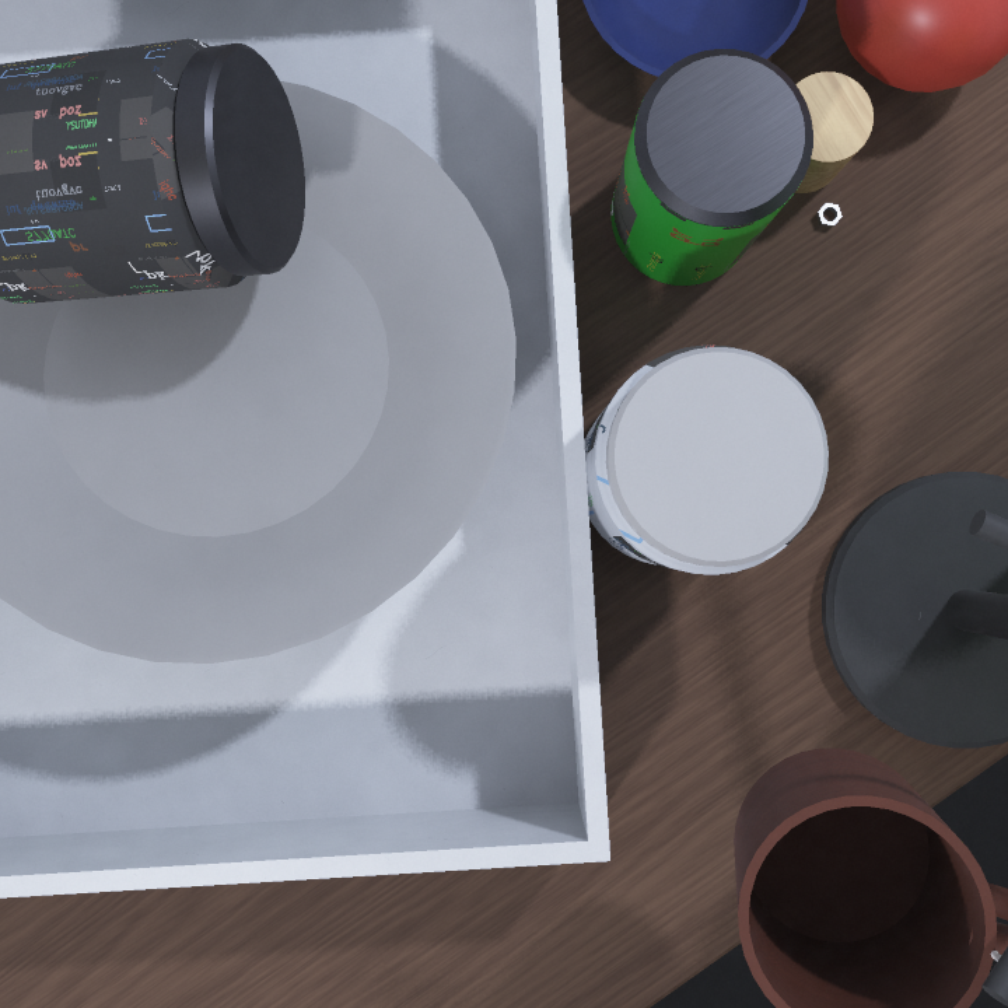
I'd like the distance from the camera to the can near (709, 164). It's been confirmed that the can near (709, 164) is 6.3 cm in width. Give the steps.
Actual size = 6.3 cm, as given
Edges: (639, 111), (770, 220)
Size in the image = sqrt((770 - 639)^2 + (220 - 111)^2) = 170 px
Focal length ≈ 1280 px
Depth = focal length * actual size / size in the image = 1280 * 6.3 / 170 = 47.4 cm
